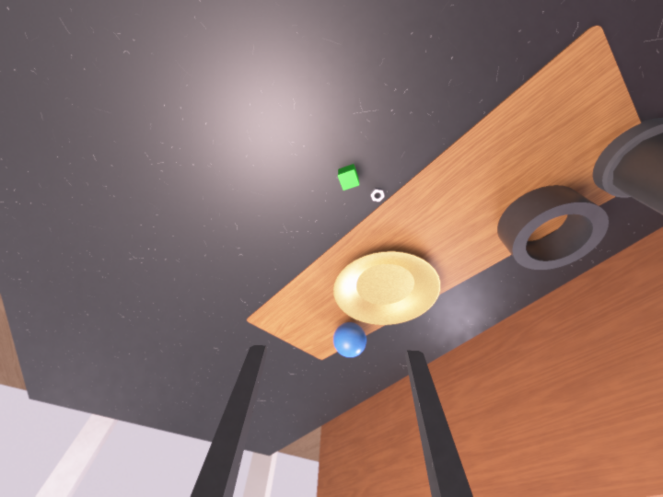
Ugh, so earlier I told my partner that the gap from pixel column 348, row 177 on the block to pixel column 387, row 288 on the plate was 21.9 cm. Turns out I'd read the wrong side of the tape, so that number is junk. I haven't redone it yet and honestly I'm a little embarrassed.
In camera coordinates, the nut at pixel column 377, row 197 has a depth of 37.8 cm.
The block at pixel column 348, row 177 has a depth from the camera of 34.2 cm.
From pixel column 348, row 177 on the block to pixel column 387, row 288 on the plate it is 23.2 cm.
